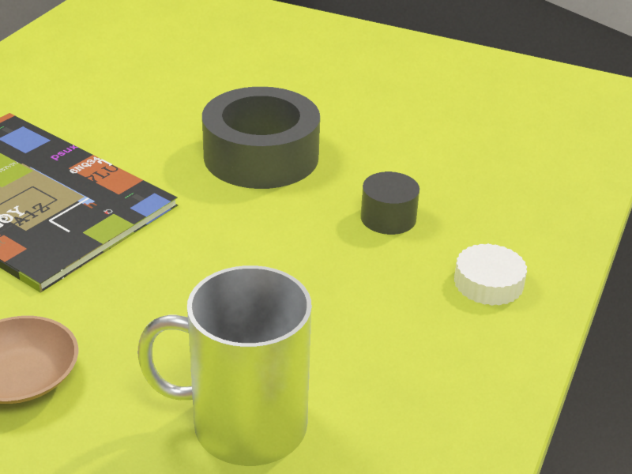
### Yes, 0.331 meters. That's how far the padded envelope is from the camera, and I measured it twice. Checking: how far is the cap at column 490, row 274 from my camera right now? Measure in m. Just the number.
0.854

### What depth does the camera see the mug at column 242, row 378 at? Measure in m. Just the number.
0.657

